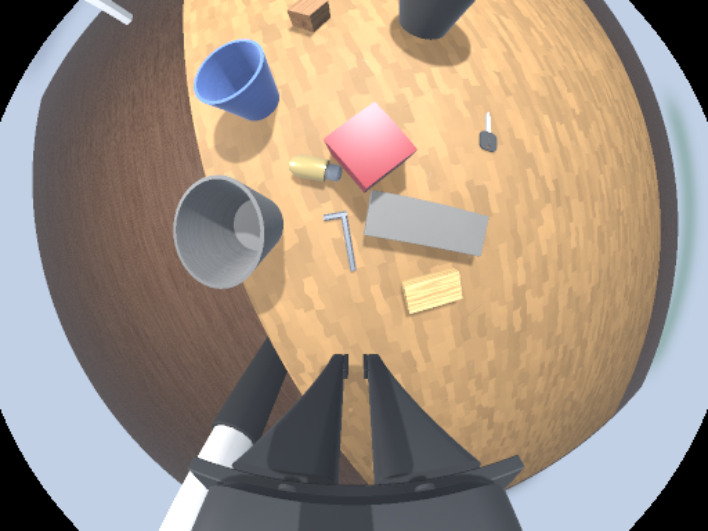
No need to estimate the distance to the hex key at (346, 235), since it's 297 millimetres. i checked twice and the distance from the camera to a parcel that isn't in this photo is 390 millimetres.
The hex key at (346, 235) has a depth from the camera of 297 millimetres.
